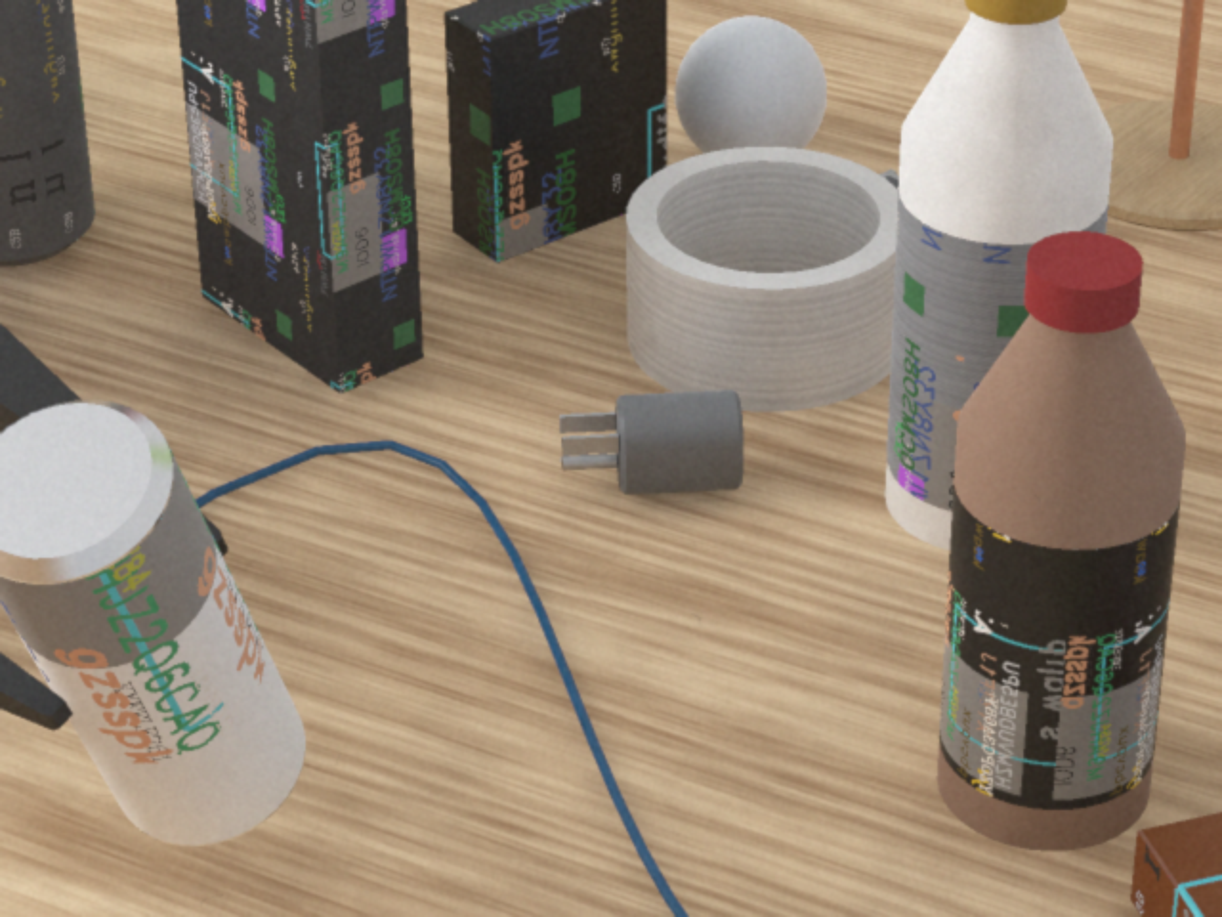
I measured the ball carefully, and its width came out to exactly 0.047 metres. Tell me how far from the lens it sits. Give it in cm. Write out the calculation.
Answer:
True size ~ 4.7 cm (from the question)
Endpoints: (675, 87), (826, 80)
Apparent size = sqrt((826 - 675)**2 + (87 - 80)**2) = 151 px
Focal length ~ 3410 px
Depth = focal length * true size / apparent size = 3410 * 4.7 / 151 = 106.1 cm
